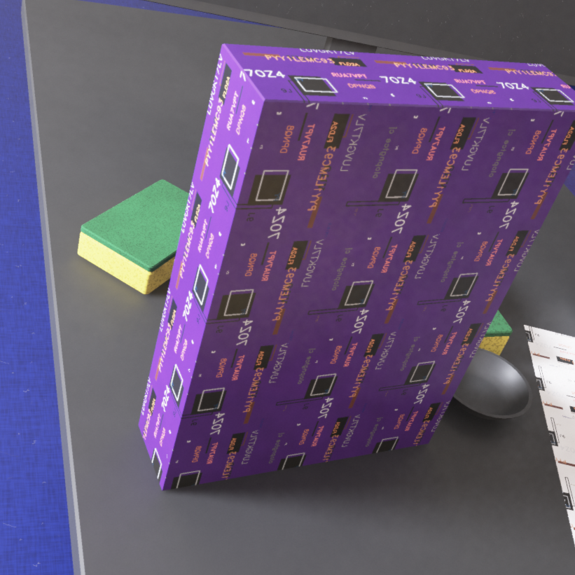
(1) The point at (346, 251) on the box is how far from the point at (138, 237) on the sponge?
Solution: 28.1 cm
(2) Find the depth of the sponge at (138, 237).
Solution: 72 cm
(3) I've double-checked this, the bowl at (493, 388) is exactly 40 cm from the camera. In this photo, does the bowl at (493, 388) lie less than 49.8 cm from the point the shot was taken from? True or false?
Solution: true
